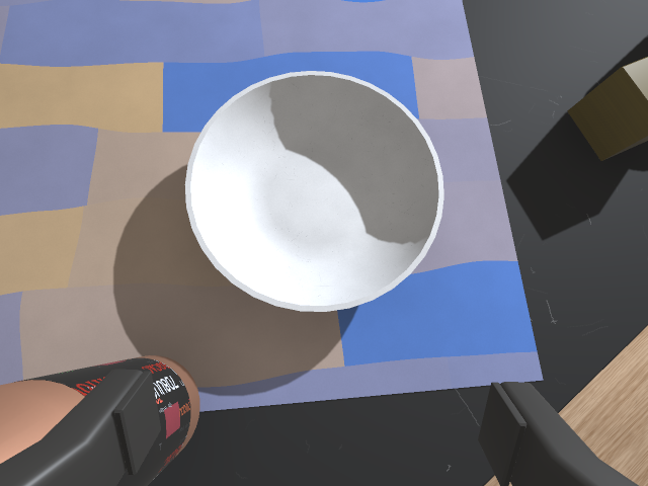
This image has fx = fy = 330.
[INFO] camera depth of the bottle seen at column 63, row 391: 10 centimetres.
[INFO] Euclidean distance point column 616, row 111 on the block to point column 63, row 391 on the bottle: 32 centimetres.
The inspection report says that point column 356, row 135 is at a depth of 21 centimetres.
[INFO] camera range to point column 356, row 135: 21 centimetres.
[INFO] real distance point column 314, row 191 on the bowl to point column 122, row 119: 13 centimetres.
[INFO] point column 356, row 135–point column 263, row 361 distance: 15 centimetres.
